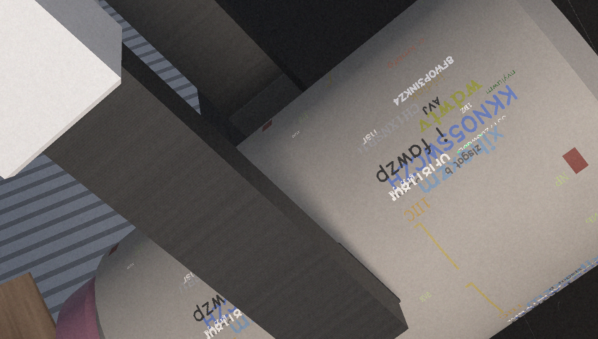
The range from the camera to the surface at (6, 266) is 180.2 centimeters.
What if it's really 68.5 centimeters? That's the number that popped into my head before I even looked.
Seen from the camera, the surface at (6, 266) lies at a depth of 180.2 centimeters.
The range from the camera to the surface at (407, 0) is 39.7 centimeters.
